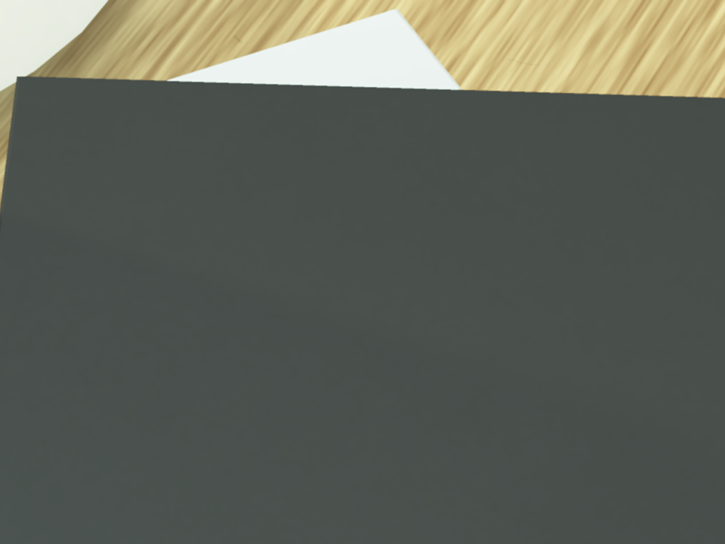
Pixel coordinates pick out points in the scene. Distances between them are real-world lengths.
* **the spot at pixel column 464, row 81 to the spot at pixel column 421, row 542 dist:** 25cm
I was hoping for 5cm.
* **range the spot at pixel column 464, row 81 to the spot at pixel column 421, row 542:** 25cm
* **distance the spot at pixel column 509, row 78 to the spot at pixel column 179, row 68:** 8cm
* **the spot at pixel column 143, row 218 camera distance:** 67cm
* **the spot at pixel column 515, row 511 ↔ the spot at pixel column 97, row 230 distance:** 11cm
